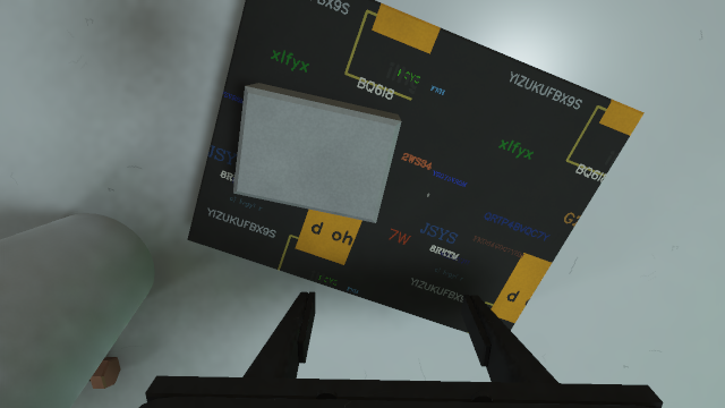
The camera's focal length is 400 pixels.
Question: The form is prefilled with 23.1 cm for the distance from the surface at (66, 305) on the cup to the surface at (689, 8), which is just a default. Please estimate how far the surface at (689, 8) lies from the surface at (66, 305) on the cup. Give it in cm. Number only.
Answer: 22.6

